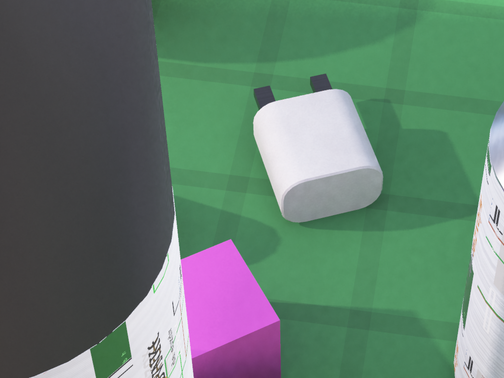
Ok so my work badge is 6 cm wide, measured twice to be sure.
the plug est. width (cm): 4
